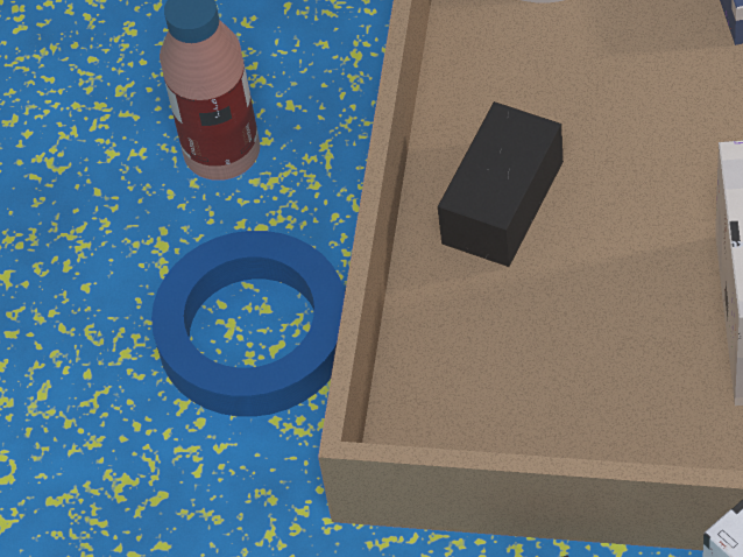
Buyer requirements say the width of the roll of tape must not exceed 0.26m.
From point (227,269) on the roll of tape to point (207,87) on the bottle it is 0.11m.
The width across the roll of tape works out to 0.11m.
